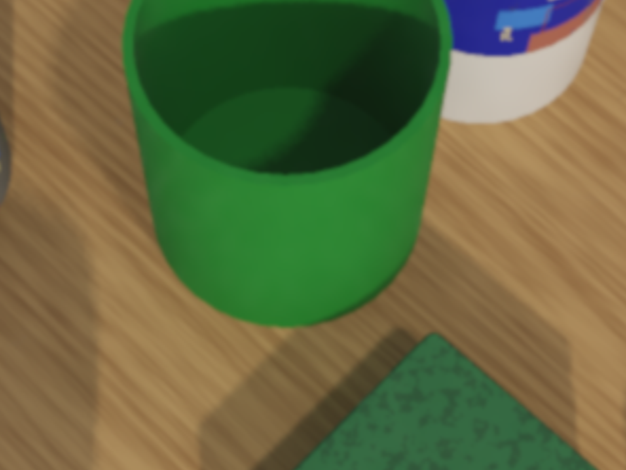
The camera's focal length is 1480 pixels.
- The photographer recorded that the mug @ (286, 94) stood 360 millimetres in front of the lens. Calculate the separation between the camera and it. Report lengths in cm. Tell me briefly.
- From what you told me, 36 centimeters.
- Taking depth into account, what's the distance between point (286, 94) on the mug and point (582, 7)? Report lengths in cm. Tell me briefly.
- I get 7.4 centimeters.
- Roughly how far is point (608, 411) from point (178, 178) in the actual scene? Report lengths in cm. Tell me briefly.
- I get 11.2 centimeters.
